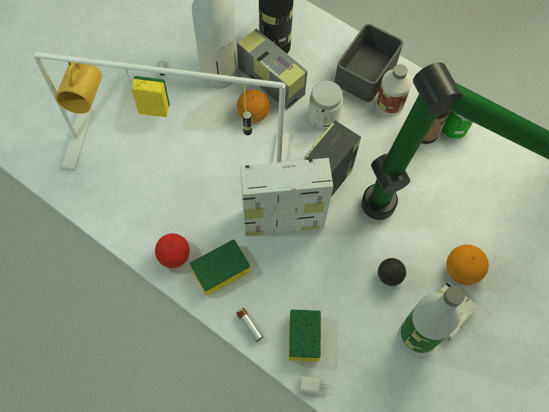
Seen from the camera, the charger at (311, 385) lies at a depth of 1.31 m.
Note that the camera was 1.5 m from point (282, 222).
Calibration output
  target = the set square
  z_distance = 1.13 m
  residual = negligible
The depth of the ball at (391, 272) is 1.46 m.
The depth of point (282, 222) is 1.5 m.
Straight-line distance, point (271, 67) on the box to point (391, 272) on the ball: 0.55 m.
